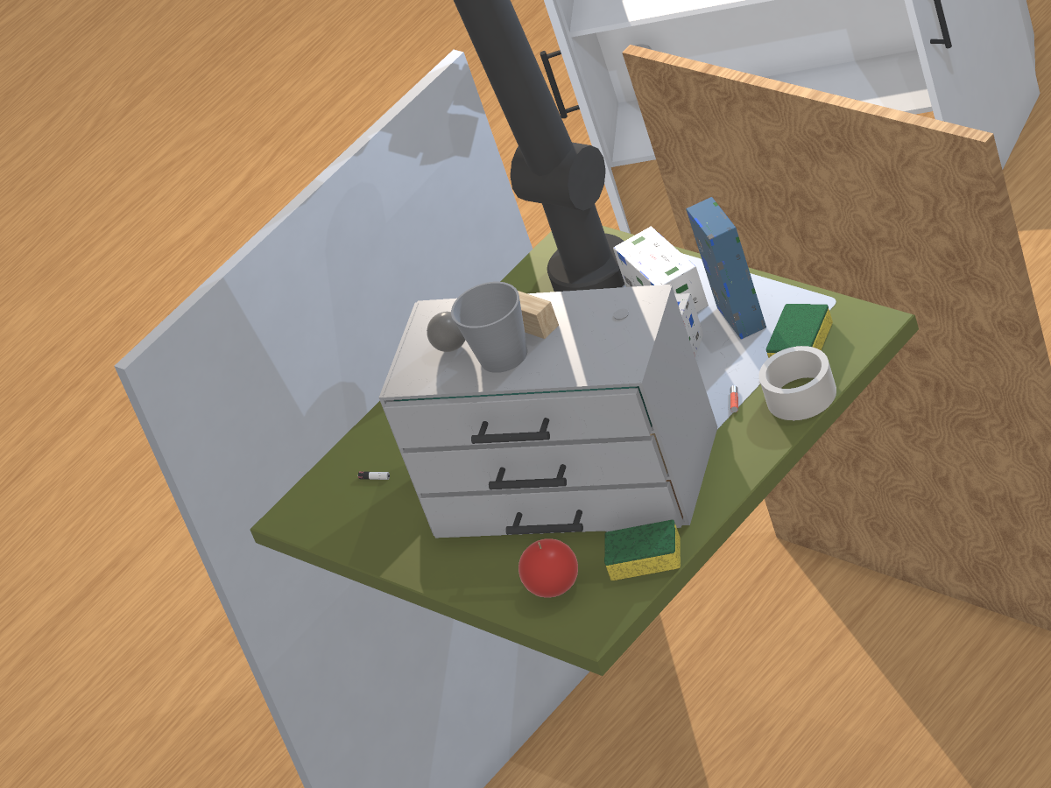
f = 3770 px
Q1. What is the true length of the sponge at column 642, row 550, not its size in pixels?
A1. 10 centimetres

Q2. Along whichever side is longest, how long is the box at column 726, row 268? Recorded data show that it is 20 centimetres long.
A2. 20 centimetres

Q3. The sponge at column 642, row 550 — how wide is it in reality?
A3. 7 centimetres

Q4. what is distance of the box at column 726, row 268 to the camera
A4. 511 centimetres

